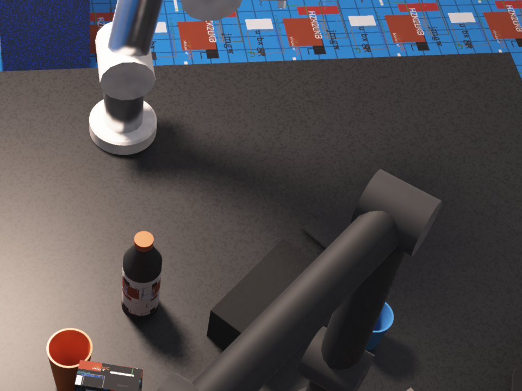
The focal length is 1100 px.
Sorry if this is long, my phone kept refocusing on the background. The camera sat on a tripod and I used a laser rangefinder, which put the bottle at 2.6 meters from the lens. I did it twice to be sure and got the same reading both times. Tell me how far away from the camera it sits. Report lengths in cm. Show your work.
Depth = 260.0 cm (your figure)
Answer: 260.0 cm
